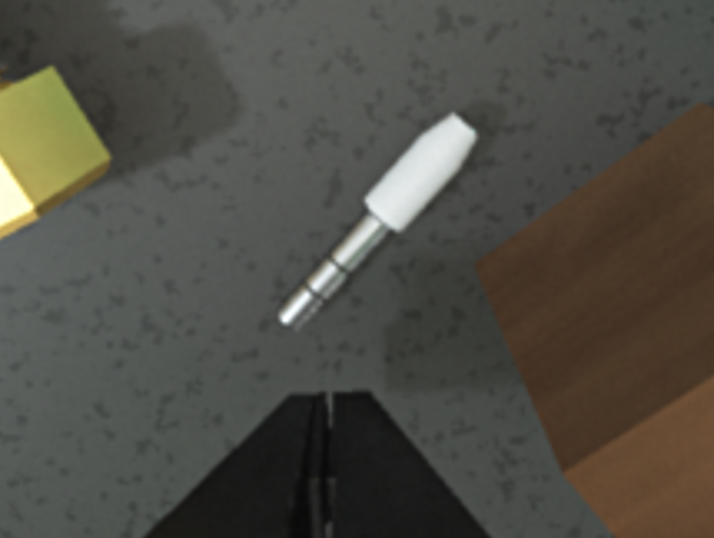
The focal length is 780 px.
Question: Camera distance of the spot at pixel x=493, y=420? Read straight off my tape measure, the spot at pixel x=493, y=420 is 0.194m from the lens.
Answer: 0.194m

